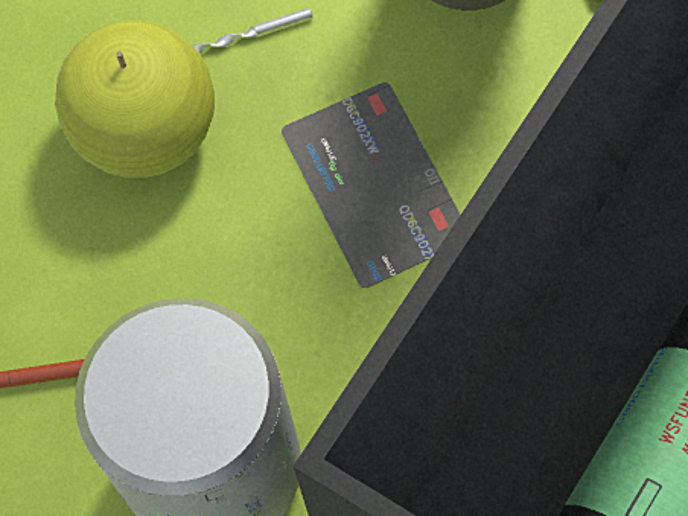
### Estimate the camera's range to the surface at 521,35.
~31.1 inches

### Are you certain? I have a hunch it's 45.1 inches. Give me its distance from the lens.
~31.1 inches

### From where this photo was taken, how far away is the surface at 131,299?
~29.7 inches

